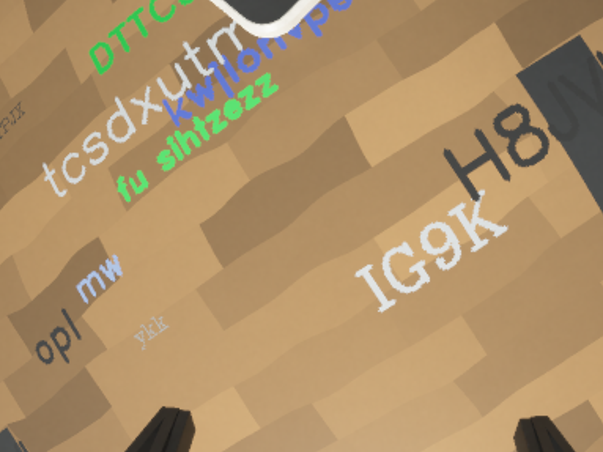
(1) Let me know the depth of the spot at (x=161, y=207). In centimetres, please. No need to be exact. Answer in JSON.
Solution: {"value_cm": 15}
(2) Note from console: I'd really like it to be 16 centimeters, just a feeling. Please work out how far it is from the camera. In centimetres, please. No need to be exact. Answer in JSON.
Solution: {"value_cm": 15}
